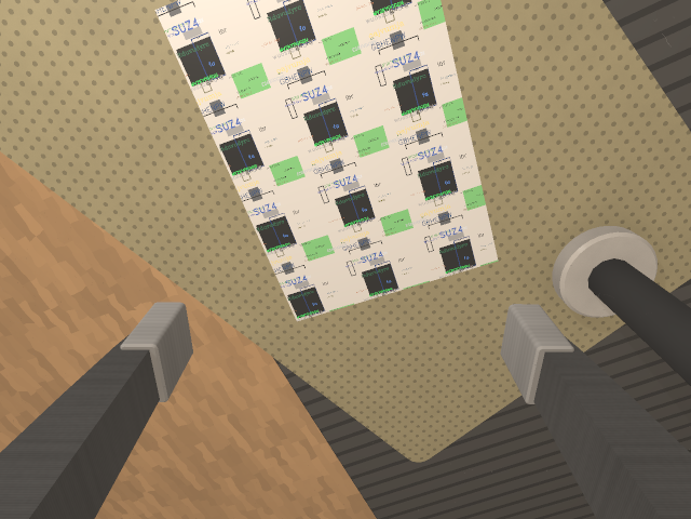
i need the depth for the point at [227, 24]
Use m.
The depth is 0.34 m.
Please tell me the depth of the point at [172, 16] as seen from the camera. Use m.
The point at [172, 16] sits about 0.34 m away.
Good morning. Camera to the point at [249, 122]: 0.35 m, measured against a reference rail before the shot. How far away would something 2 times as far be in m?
Going by the figure you gave, it's 0.7 m.
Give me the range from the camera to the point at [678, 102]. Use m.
It's 0.35 m away.
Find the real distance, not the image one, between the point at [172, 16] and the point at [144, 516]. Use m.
1.94 m
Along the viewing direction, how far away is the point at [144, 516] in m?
That's 1.71 m.
